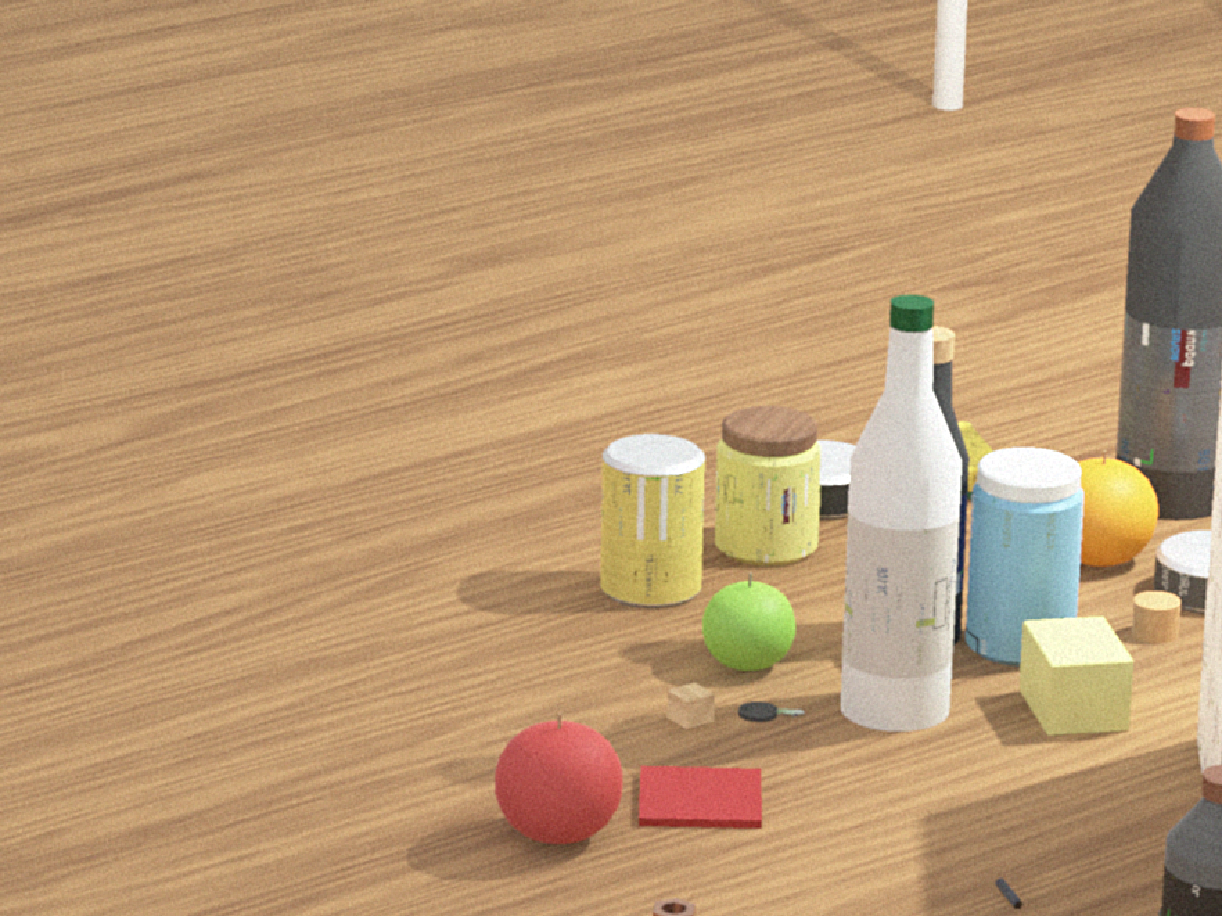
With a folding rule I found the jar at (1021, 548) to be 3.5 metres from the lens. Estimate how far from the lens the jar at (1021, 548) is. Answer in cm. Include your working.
Depth ≈ 350.0 cm (from the question)
There's nothing to calculate: the depth is 350.0 cm.
